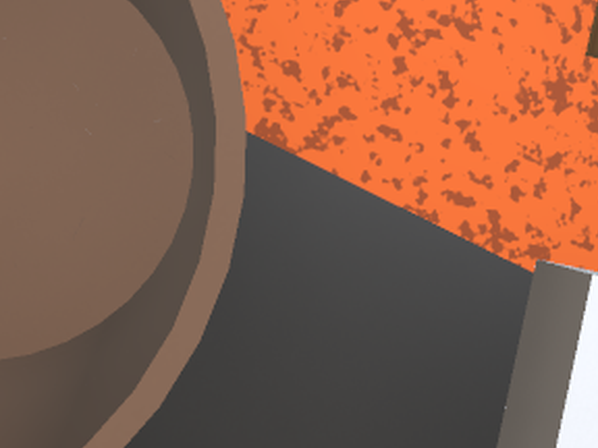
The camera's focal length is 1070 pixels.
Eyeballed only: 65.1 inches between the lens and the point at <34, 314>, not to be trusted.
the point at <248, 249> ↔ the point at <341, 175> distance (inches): 1
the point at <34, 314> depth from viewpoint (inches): 8.3
